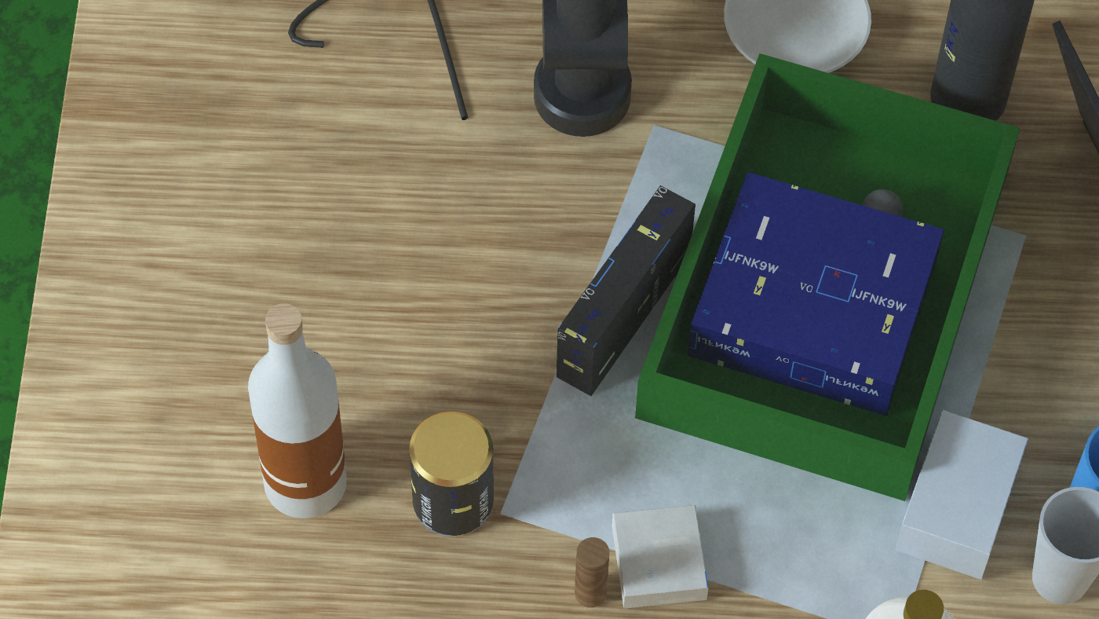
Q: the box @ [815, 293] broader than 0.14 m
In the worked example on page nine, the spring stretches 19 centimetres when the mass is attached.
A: yep
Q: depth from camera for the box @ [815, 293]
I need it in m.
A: 2.7 m
